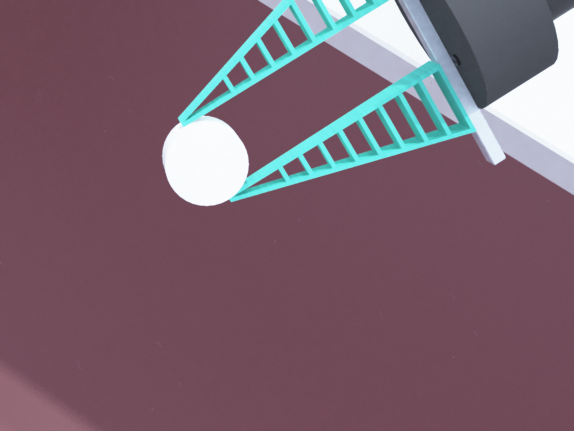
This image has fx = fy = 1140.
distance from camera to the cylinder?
0.44 m
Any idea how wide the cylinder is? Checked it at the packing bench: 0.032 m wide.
0.032 m
